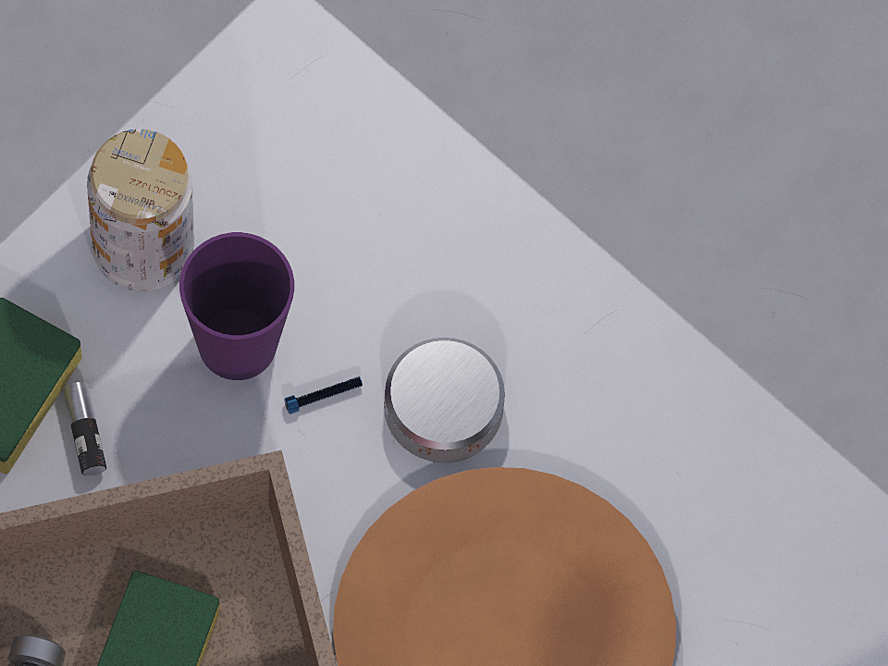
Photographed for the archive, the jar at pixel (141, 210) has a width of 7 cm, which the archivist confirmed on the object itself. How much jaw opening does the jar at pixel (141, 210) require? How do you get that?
True size = 7.0 cm (from the question)
No estimate is needed, so the answer is 7.0 cm.
